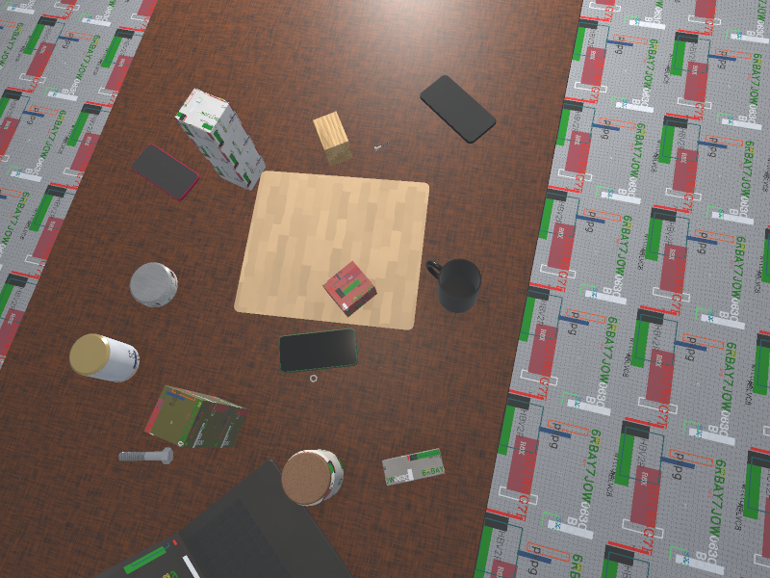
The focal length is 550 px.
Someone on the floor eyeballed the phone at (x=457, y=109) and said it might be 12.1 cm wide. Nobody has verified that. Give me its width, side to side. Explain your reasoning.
Distance from the camera: about 115.1 cm
Opposite edges: (446, 121), (470, 95)
Span in the image = sqrt((470 - 446)^2 + (121 - 95)^2) = 35 px
Actual span = distance from the camera * span in the image / focal length = 115.1 * 35 / 550 = 7.3 cm
